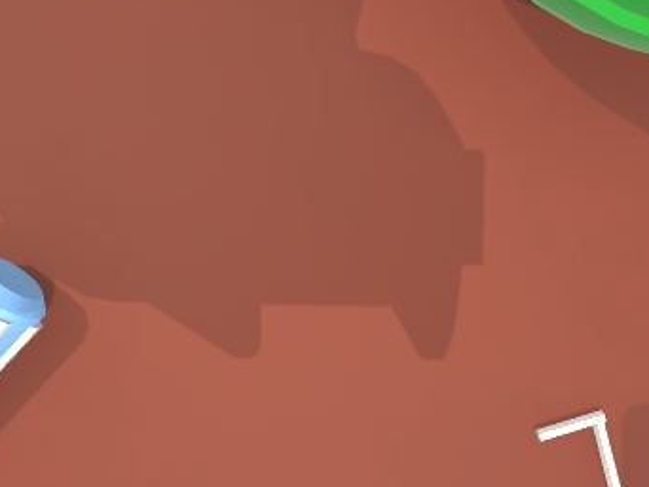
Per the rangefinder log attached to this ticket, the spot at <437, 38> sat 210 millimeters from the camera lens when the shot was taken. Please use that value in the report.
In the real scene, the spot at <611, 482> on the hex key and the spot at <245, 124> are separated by 180 millimeters, point to point.
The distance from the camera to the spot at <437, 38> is 210 millimeters.
